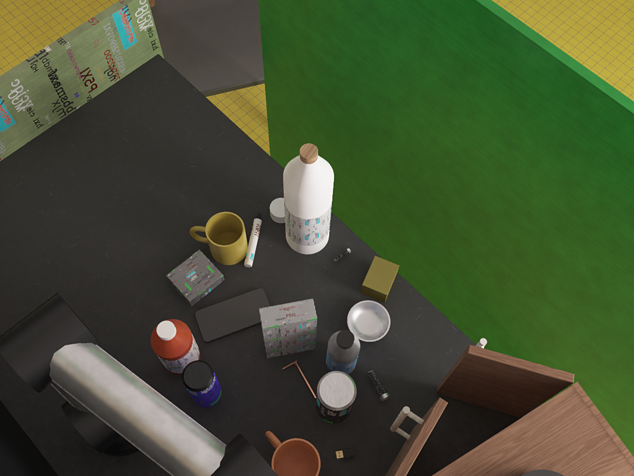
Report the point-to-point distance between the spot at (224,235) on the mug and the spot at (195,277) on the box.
Approximately 11.6 cm

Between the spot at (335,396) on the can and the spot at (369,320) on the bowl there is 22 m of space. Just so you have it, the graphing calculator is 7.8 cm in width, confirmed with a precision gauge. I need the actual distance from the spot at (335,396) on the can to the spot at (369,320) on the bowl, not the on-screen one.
Roughly 22 cm. The 22 m figure must have the wrong number or unit.

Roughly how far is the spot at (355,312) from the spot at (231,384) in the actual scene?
Approximately 26.9 cm

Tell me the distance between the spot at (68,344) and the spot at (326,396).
Approximately 41.3 cm

